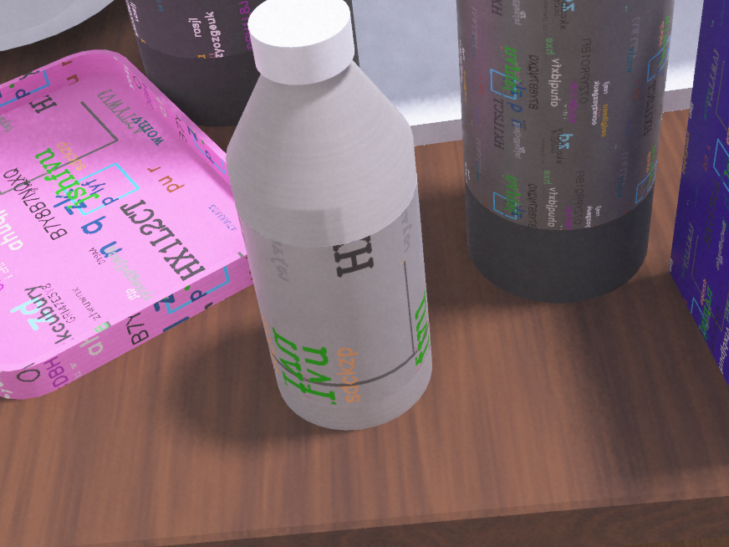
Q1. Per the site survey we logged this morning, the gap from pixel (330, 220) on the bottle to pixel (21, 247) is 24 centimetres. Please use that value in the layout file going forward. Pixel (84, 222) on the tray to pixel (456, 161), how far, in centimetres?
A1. 19.3 centimetres

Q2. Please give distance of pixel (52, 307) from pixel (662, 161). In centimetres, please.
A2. 30.9 centimetres

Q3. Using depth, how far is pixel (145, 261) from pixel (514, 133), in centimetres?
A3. 20.1 centimetres

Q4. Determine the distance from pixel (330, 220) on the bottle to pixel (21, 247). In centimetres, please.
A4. 24 centimetres

